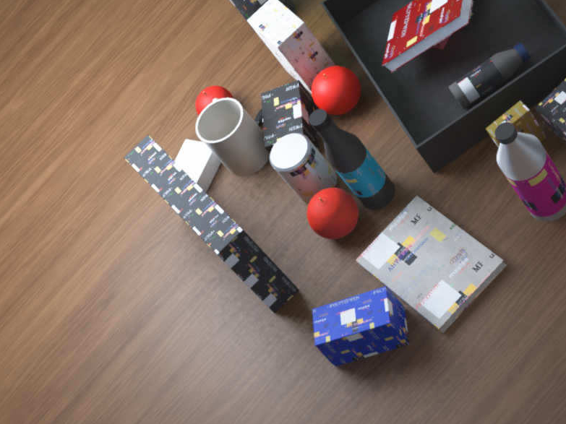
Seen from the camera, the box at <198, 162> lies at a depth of 2.96 metres.
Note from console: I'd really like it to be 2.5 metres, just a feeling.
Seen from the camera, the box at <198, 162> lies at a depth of 2.96 metres.
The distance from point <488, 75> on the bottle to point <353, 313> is 0.46 metres.
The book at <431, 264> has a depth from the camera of 2.65 metres.
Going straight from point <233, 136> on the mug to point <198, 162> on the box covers 0.12 metres.
